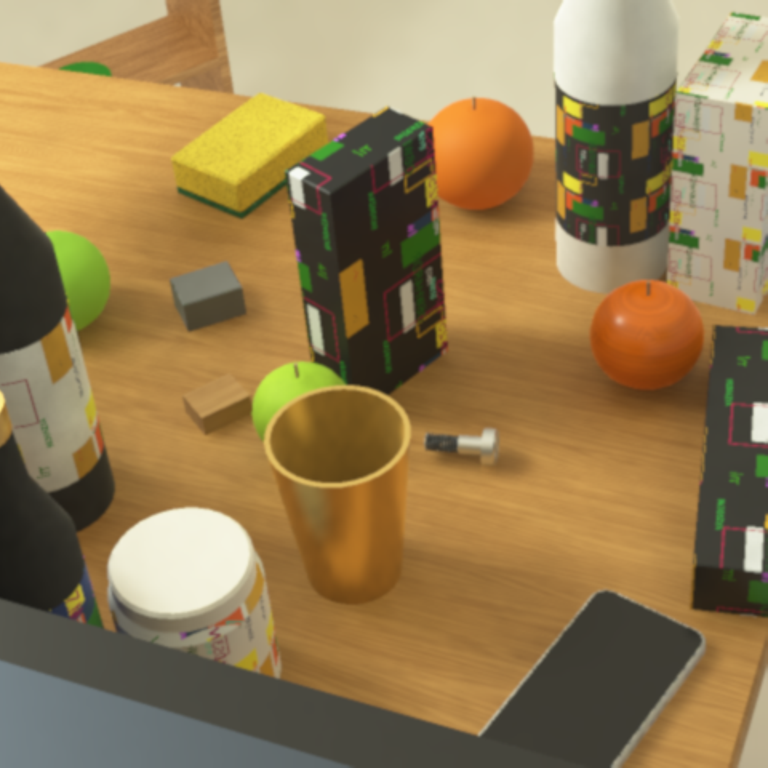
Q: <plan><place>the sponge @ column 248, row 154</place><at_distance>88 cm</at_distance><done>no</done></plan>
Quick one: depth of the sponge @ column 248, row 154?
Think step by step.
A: True span ≈ 11.4 cm
Edges: (192, 198), (310, 110)
Span in the image = √((310 − 192)² + (198 − 110)²) = 147 px
Focal length ≈ 1670 px
Distance = focal length × true span / span in the image = 1670 × 11.4 / 147 = 129.5 cm
